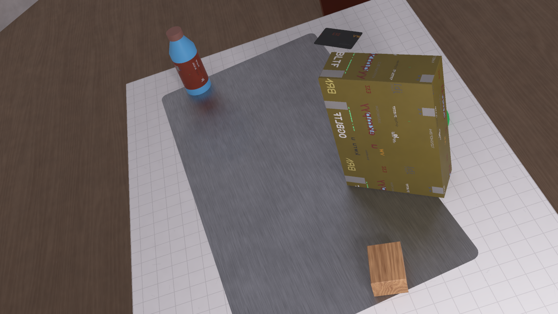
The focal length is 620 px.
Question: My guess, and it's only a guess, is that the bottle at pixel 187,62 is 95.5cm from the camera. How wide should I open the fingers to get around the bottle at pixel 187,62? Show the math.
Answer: Depth ≈ 118.9 cm
Edge pixels: (175, 66), (198, 55)
Span in the image = sqrt((198 - 175)^2 + (66 - 55)^2) = 25 px
Physical span = depth * span in the image / focal length = 118.9 * 25 / 620 = 4.8 cm
